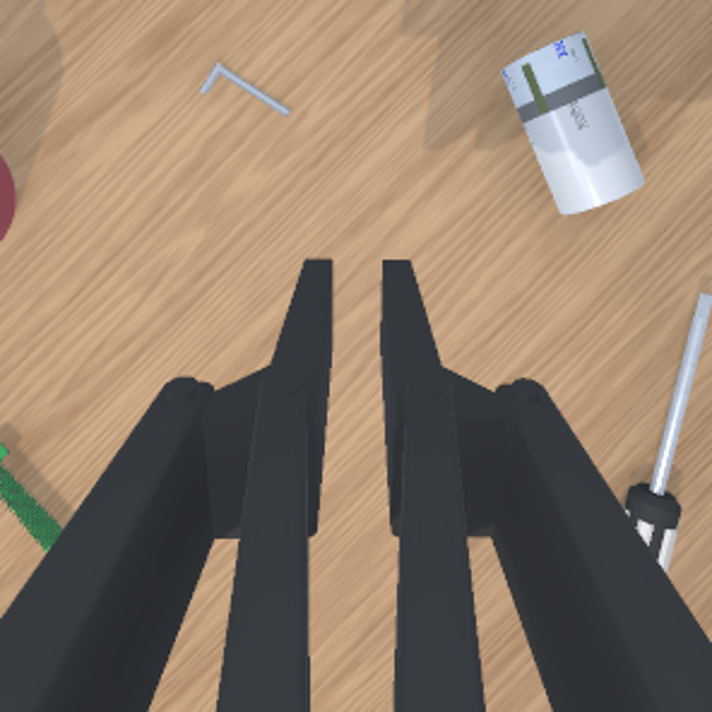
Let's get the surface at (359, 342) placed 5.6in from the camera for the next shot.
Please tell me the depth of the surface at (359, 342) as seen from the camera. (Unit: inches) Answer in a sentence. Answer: In camera coordinates, the surface at (359, 342) has a depth of 10in.
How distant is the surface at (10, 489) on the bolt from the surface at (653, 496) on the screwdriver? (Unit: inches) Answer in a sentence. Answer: Going straight from the surface at (653, 496) on the screwdriver to the surface at (10, 489) on the bolt covers 9.9in.
